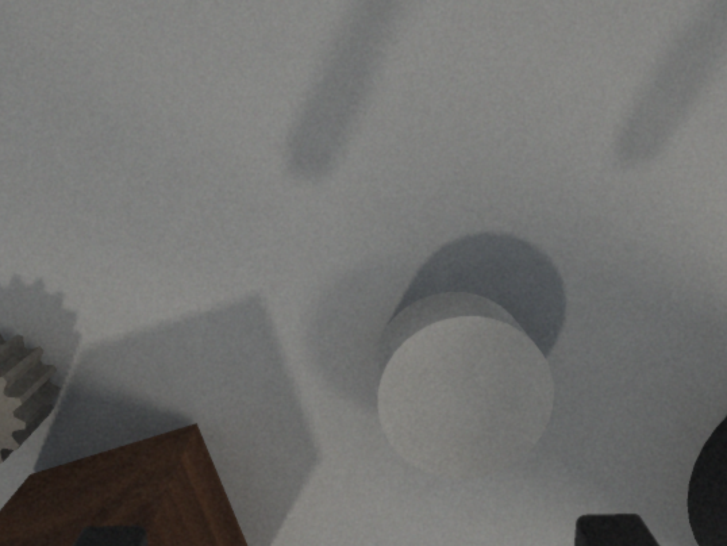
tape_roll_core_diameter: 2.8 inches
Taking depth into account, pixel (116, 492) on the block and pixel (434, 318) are 3.2 inches apart.
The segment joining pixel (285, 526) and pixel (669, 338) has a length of 4.4 inches.
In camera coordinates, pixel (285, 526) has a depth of 7 inches.
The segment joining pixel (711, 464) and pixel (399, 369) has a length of 3.6 inches.
